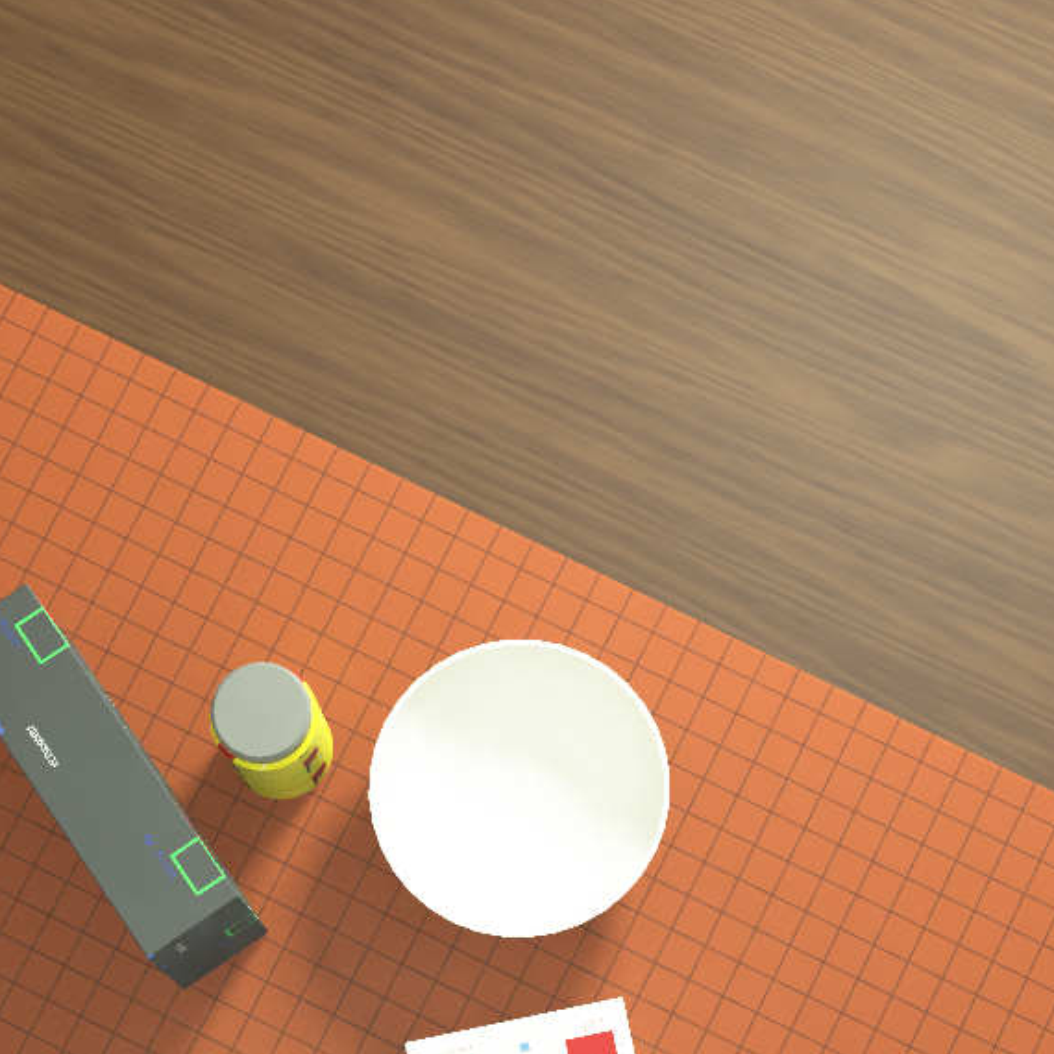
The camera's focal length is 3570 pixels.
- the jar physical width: 0.06 metres
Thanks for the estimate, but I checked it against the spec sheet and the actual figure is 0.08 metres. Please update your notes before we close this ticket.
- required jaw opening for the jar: 0.08 metres
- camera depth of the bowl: 2.89 metres
